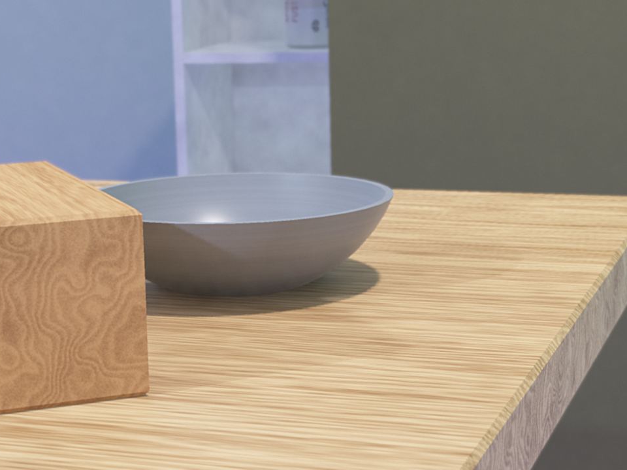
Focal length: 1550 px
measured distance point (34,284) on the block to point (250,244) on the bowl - 12.6 centimeters
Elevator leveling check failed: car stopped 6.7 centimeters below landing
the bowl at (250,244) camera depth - 54.7 centimeters
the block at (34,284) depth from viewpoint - 43.4 centimeters
